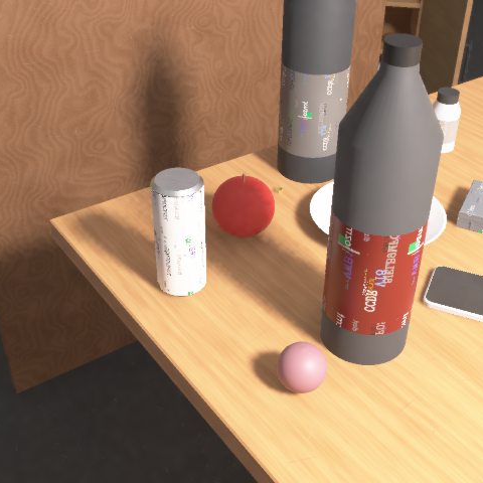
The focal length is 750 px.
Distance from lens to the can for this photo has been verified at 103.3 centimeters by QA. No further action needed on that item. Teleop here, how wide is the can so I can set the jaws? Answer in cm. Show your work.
Distance from the camera = 103.3 cm (your figure)
Edge pixels: (154, 233), (204, 231)
Size in the image = √((204 − 154)² + (233 − 231)²) = 50 px
Real size = distance from the camera × size in the image / focal length = 103.3 × 50 / 750 = 6.9 cm
